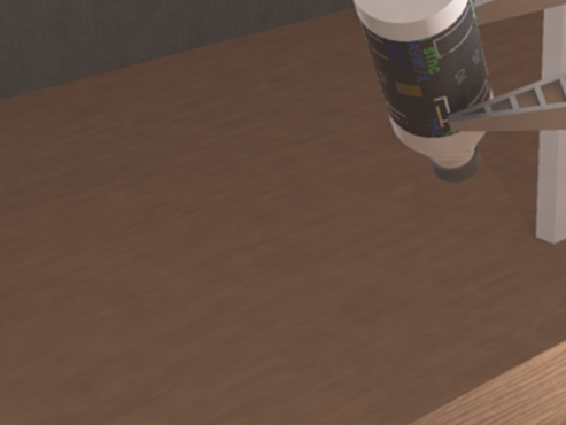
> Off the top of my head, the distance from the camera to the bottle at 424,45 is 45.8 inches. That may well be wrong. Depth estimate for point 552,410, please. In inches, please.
35.6
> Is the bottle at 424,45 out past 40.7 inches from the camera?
No.
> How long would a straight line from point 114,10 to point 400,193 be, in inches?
41.6
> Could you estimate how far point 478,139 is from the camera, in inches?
36.7
